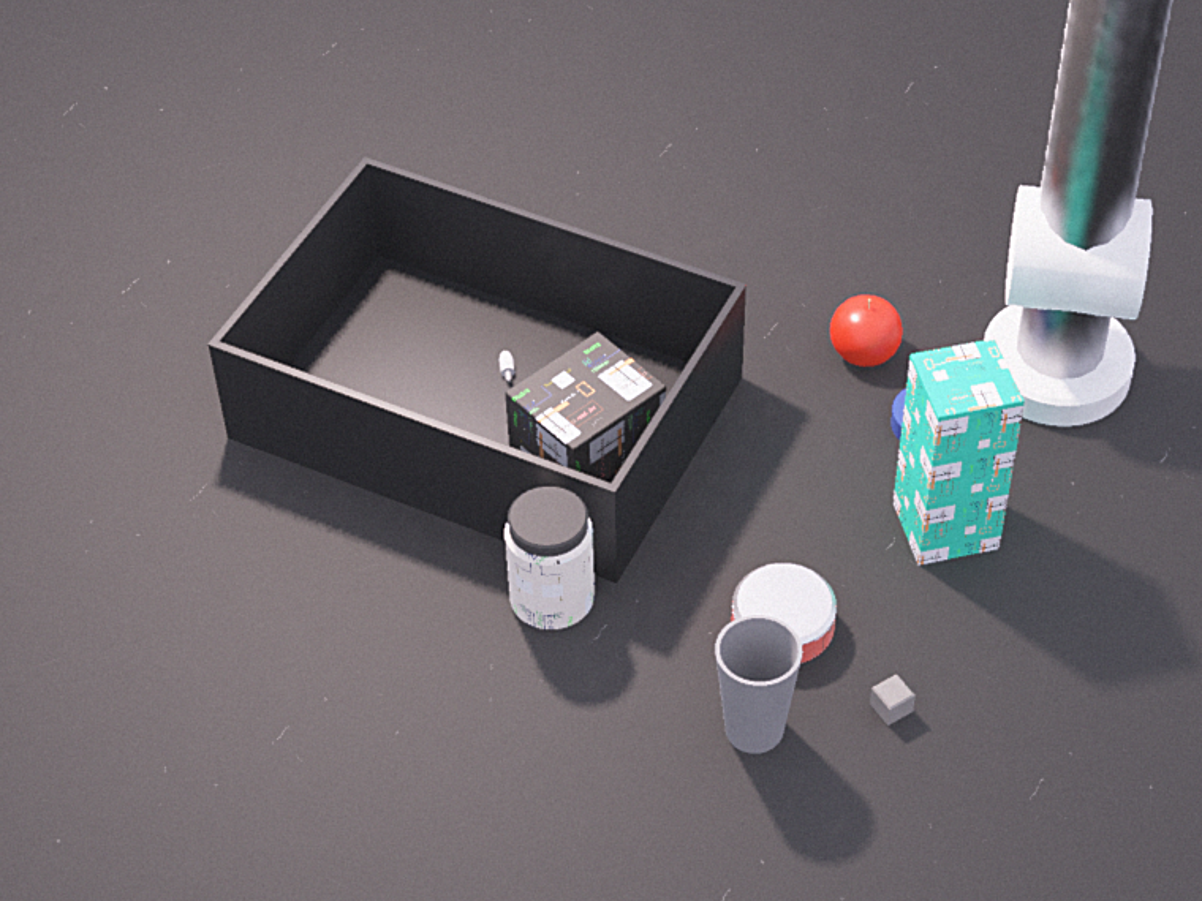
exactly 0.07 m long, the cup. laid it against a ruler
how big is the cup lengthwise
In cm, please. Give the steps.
Actual span ≈ 7.0 cm (as stated)
No estimate is needed, so the answer is 7.0 cm.
